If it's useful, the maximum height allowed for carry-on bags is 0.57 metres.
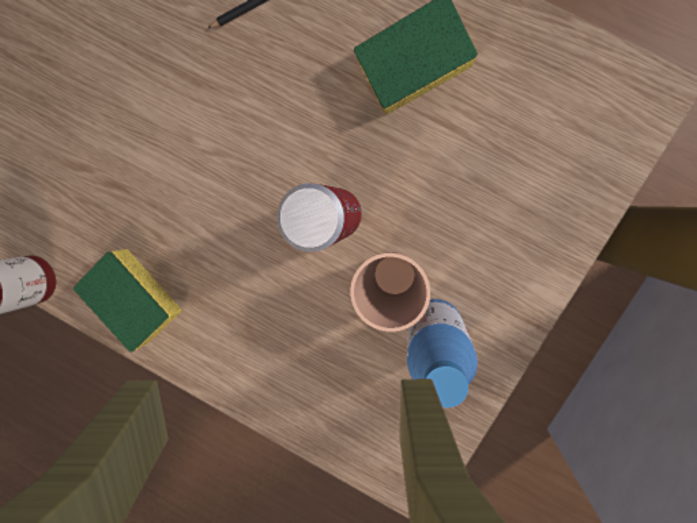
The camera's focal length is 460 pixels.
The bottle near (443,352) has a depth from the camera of 0.347 metres.
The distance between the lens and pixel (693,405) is 0.718 metres.
